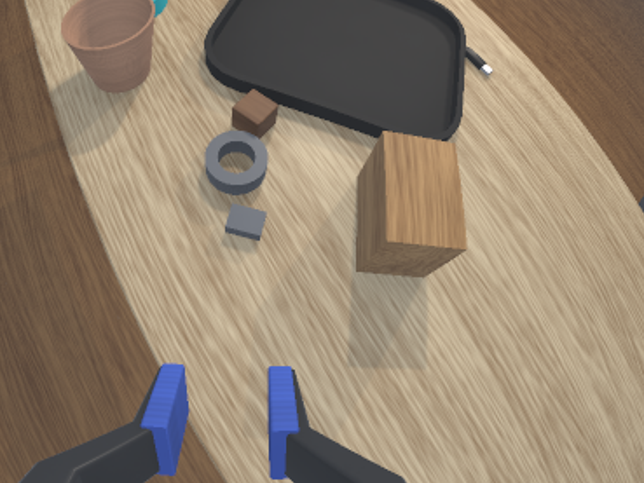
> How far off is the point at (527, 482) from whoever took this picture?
Roughly 0.317 meters.
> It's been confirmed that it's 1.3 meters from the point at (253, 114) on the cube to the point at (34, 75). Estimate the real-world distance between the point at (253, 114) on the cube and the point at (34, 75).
I'll go with the given 1.3 meters.
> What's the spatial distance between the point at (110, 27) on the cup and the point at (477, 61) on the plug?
I get 0.457 meters.
